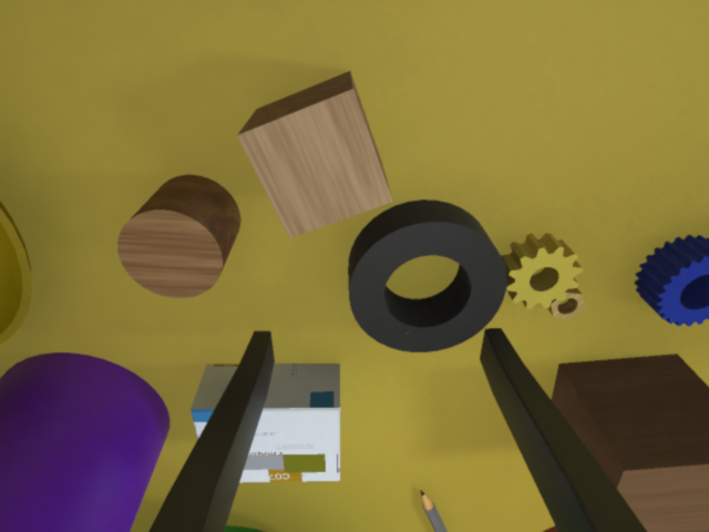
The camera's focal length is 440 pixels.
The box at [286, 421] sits 183 mm from the camera.
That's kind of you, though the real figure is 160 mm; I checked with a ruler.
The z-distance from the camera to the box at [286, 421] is 160 mm.
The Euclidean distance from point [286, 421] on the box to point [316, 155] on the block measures 101 mm.
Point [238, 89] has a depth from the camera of 123 mm.
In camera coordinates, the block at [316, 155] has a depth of 105 mm.
